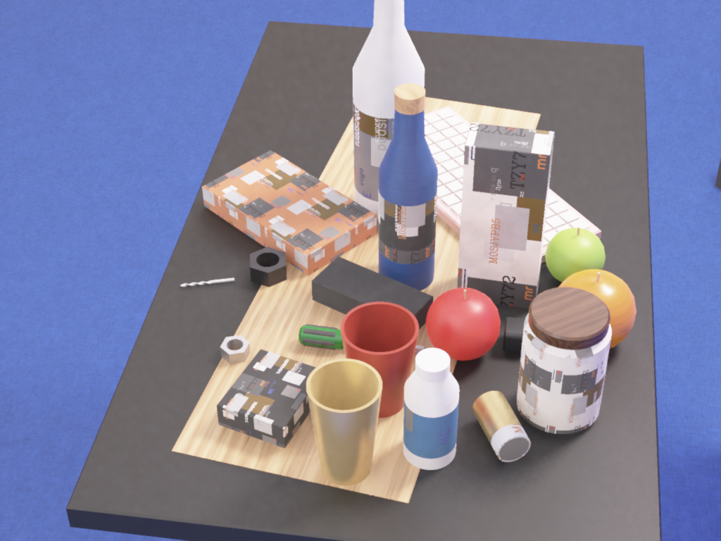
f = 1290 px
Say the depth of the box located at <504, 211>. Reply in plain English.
Somewhere near 1273 millimeters.

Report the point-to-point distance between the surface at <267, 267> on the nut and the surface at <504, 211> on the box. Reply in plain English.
It's about 265 millimeters.

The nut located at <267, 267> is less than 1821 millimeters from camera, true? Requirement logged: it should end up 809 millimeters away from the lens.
yes

